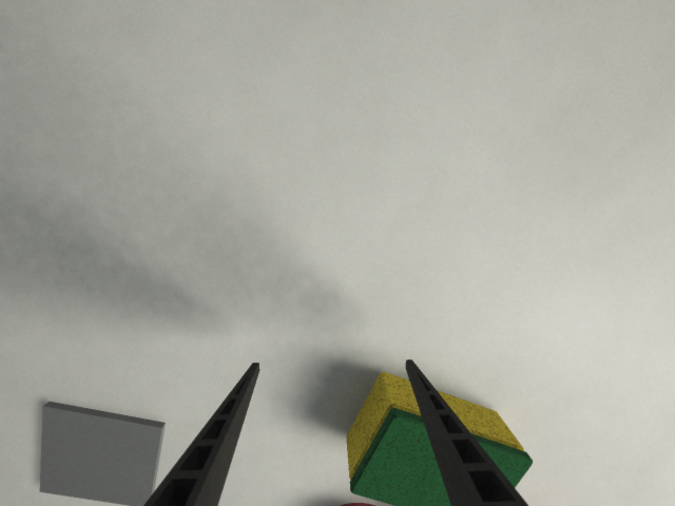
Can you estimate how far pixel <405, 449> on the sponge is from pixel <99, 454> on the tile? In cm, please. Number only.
19.2
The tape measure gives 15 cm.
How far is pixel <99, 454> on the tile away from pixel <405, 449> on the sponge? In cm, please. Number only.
15
